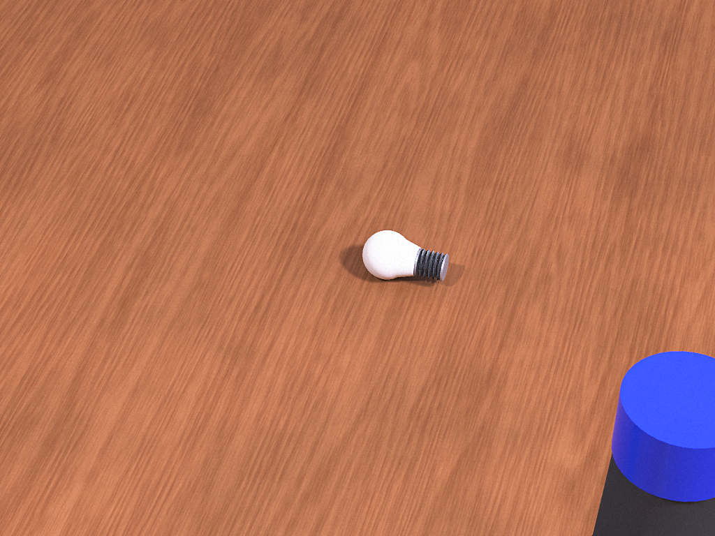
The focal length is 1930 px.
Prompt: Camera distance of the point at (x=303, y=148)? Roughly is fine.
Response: 0.86 meters

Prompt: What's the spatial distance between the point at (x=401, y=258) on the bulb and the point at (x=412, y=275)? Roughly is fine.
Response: 0.01 meters

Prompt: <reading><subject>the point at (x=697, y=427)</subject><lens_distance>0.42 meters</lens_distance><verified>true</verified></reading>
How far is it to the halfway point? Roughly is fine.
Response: 0.21 meters

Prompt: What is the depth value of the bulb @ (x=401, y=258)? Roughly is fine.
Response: 0.79 meters

